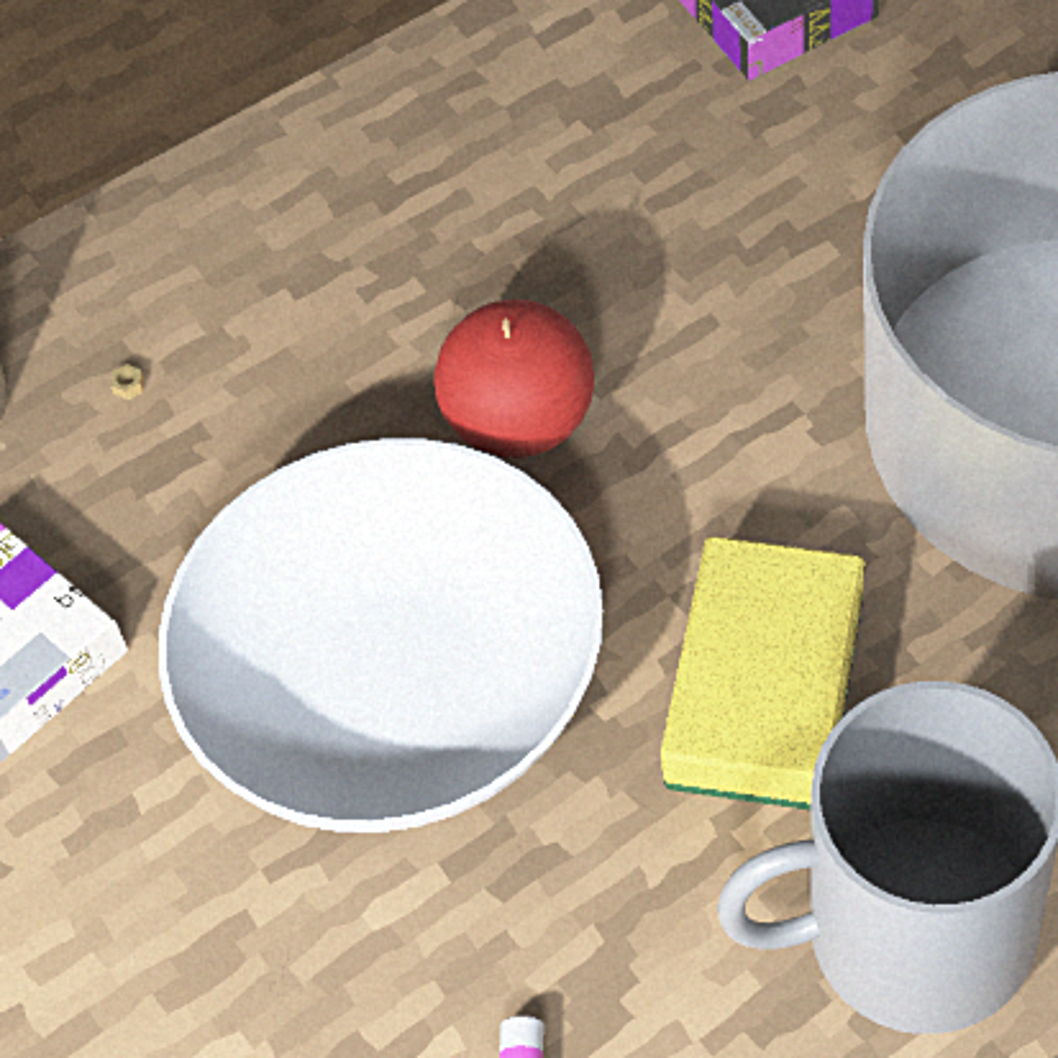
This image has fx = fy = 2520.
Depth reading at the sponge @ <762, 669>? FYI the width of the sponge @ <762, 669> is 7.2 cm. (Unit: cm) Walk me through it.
Real span = 7.2 cm, as given
Opposite edges: (679, 659), (846, 686)
Apparent span = sqrt((846 - 679)^2 + (686 - 659)^2) = 169 px
Distance from the camera = focal length * real span / apparent span = 2520 * 7.2 / 169 = 107.4 cm
